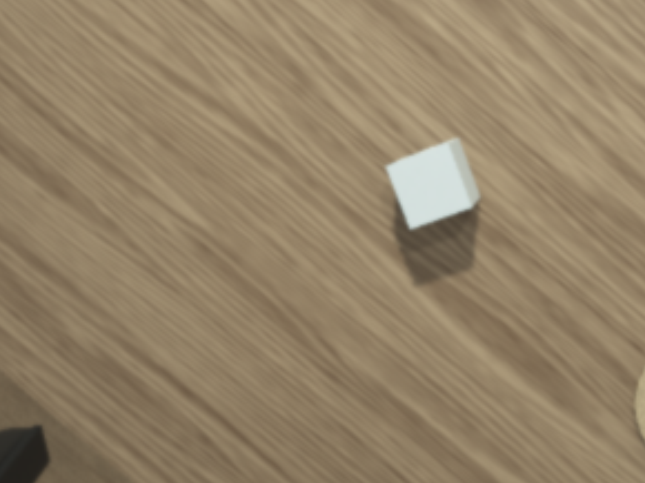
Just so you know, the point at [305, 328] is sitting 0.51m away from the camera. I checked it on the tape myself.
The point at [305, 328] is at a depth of 0.51m.
